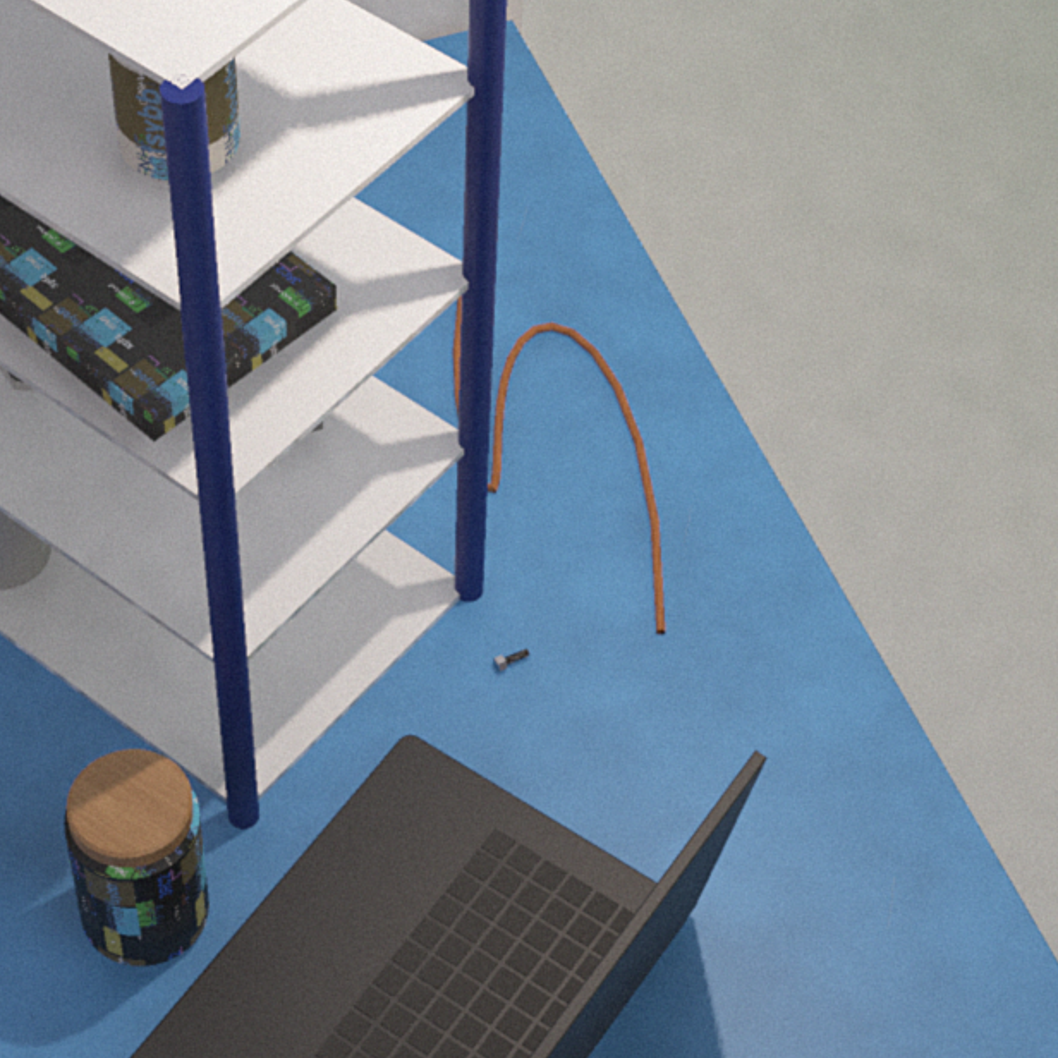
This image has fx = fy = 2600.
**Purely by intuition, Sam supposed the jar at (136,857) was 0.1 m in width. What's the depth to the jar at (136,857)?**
1.48 m

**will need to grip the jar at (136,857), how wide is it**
0.08 m

